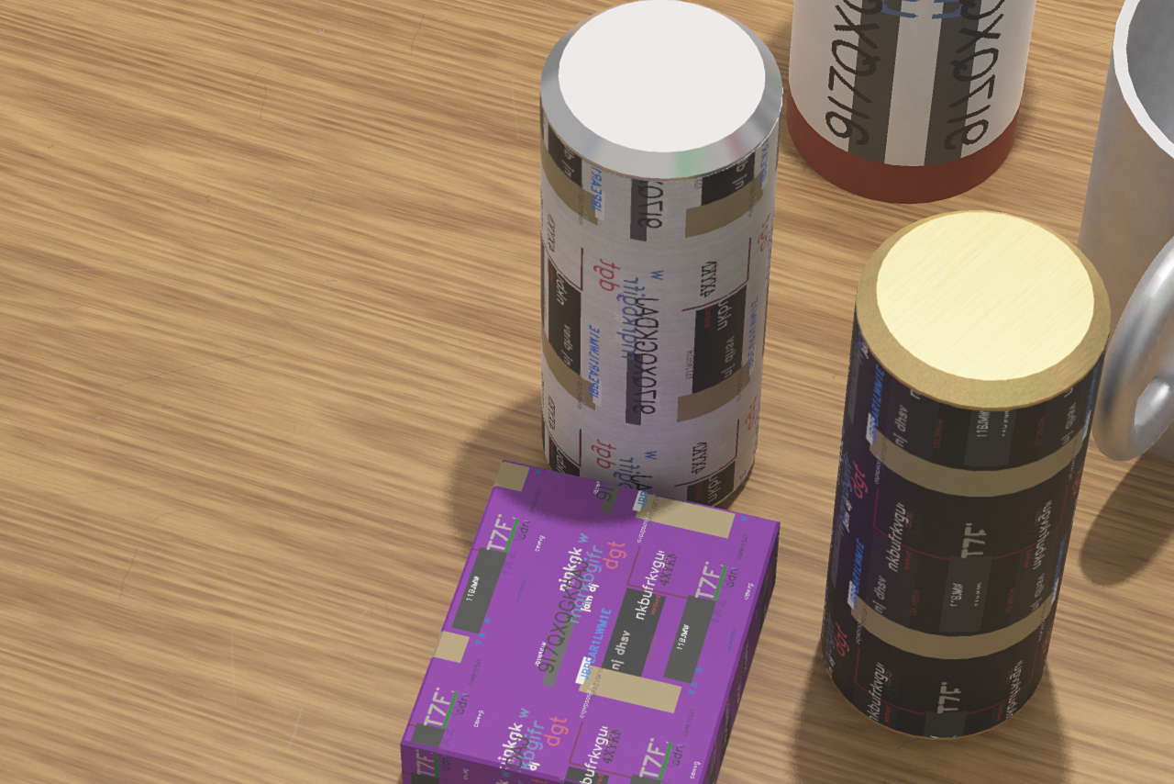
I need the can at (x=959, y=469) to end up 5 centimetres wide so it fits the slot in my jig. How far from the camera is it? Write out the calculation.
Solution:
True span ≈ 5.2 cm
Edge pixels: (839, 460), (1078, 490)
Apparent span = √((1078 - 839)² + (490 - 460)²) = 241 px
Focal length ≈ 3620 px
Distance from the camera = focal length × true span / apparent span = 3620 × 5.2 / 241 = 78.1 cm
